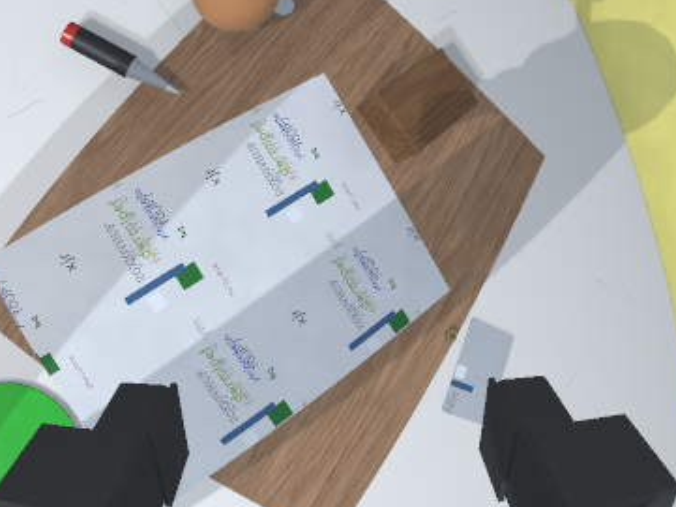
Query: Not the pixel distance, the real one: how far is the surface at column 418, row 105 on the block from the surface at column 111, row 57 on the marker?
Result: 235 mm
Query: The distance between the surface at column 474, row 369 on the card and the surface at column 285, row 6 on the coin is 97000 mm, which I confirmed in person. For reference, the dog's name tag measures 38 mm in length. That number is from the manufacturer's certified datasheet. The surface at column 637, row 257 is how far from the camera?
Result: 582 mm
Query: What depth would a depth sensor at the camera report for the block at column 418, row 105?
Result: 423 mm
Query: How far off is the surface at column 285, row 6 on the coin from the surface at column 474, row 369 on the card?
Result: That 97000 mm doesn't fit this picture. I'd estimate 348 mm.
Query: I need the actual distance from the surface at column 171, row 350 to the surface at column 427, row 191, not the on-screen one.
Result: 245 mm
